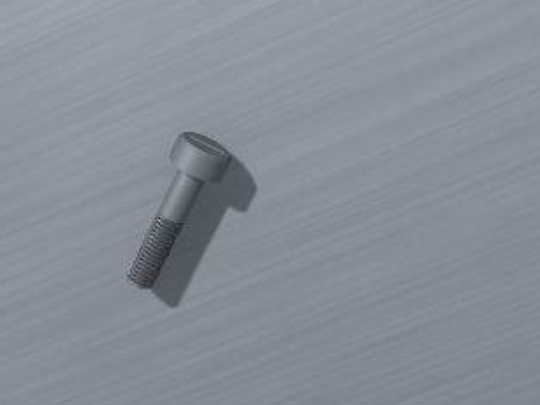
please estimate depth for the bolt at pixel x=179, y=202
about 0.179 meters

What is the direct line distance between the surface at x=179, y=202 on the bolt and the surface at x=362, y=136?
about 0.039 meters

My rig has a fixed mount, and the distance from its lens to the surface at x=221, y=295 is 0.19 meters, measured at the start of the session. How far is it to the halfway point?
0.095 meters

